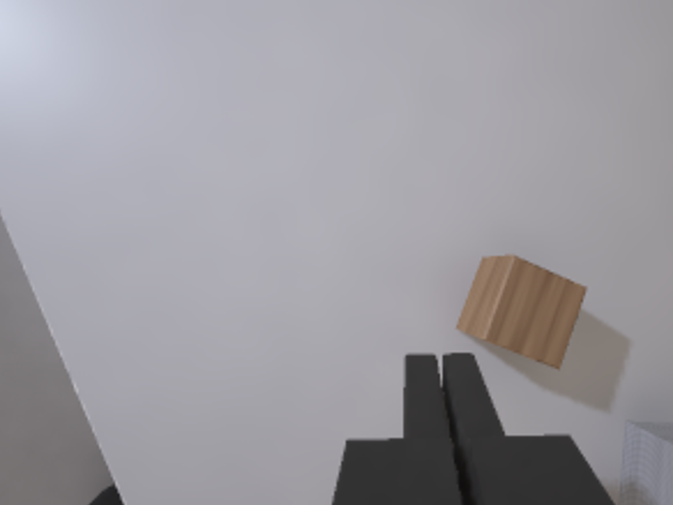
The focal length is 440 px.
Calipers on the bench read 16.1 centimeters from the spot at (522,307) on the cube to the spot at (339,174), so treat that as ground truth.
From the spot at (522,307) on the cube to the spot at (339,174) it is 16.1 centimeters.
